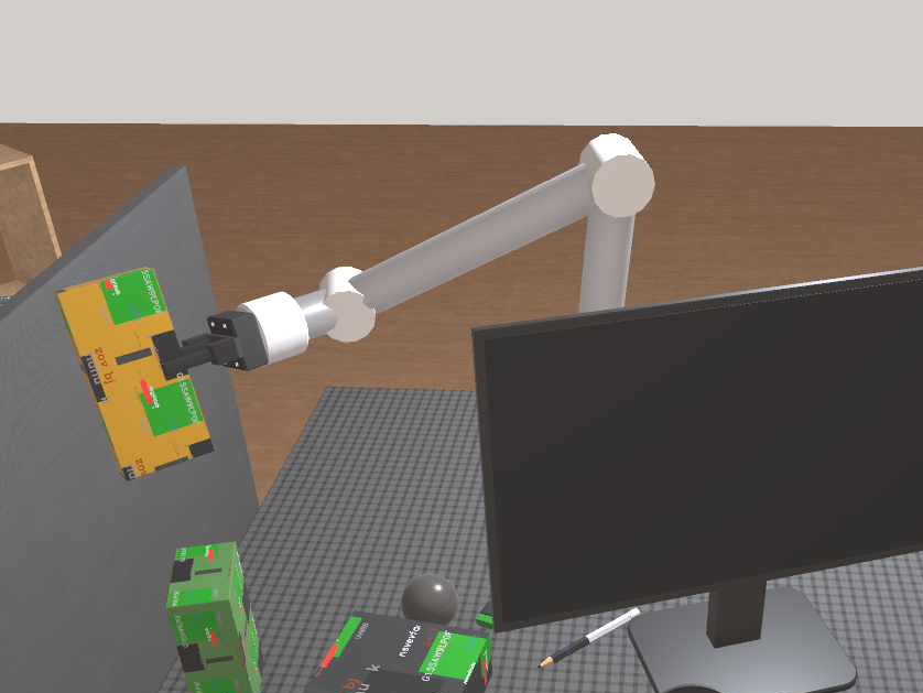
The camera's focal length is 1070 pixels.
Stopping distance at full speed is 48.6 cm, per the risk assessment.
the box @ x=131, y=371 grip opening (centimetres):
9.5
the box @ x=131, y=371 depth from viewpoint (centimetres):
109
